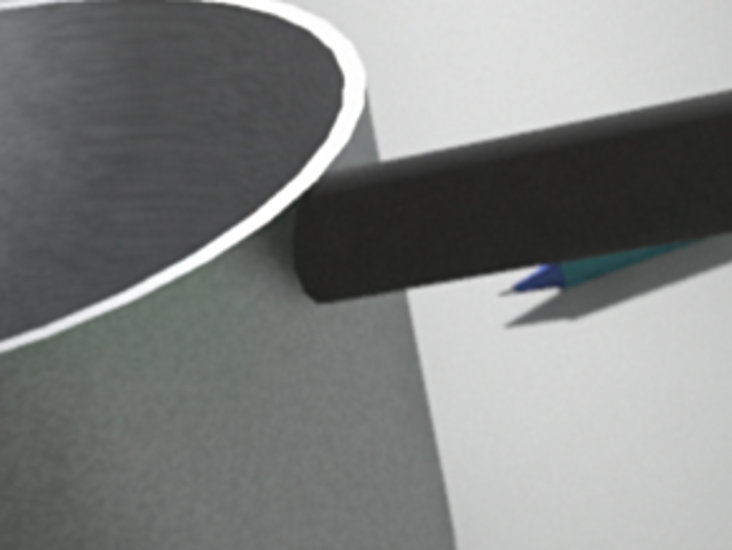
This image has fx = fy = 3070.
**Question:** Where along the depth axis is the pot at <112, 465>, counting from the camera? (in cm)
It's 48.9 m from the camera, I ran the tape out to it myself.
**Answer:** That 48.9 m doesn't fit this picture. I'd estimate 48.9 cm.

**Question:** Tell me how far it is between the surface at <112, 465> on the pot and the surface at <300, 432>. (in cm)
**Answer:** 3.8 cm.

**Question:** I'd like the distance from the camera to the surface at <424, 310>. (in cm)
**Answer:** 67.5 cm.

